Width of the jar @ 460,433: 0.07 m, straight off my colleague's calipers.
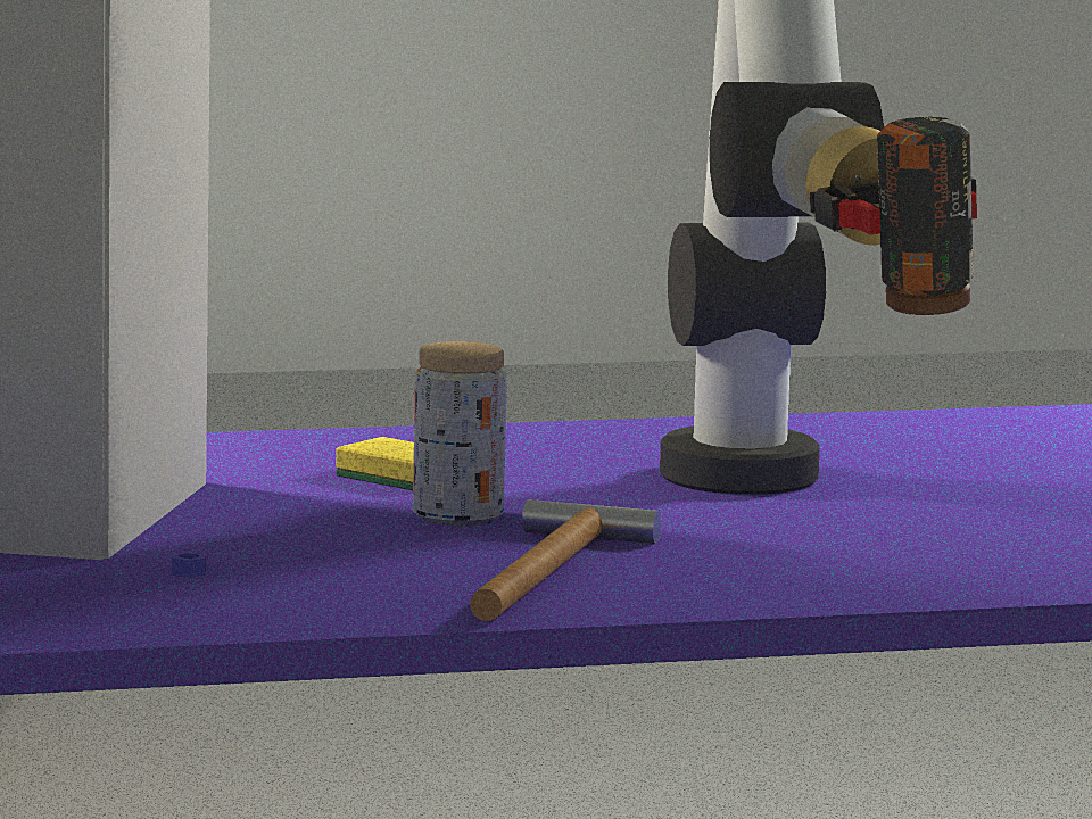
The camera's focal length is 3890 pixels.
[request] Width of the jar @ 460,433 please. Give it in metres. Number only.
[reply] 0.07
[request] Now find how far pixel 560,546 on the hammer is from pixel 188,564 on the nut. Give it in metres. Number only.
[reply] 0.27
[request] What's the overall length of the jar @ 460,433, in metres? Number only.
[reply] 0.14
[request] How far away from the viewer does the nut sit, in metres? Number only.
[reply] 2.81
